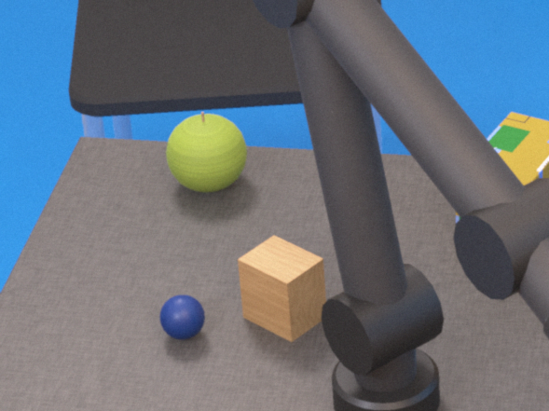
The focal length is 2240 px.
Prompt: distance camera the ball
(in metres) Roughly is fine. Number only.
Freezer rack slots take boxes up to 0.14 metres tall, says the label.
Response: 2

